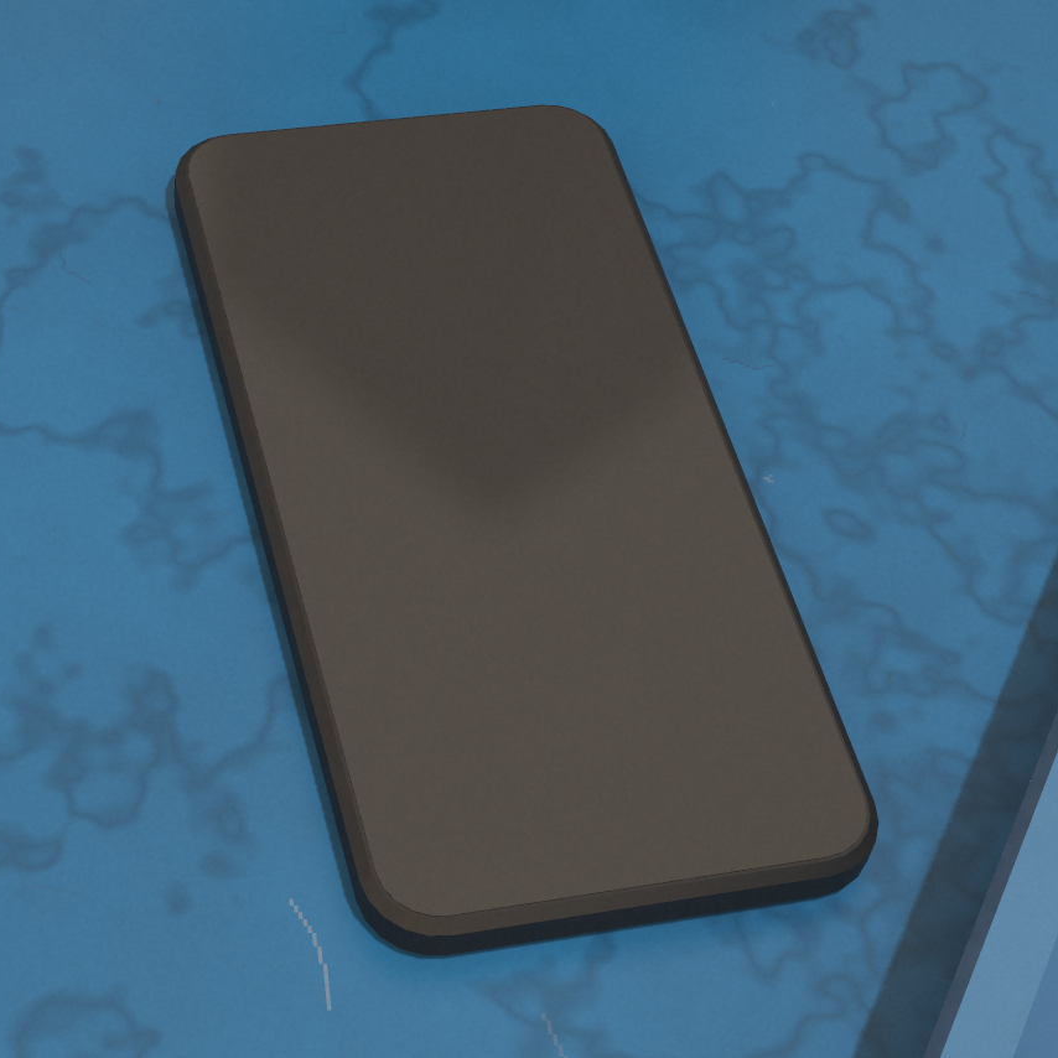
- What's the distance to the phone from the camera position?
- approx. 410 millimeters
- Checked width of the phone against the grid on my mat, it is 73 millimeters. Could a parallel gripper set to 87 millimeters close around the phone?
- yes
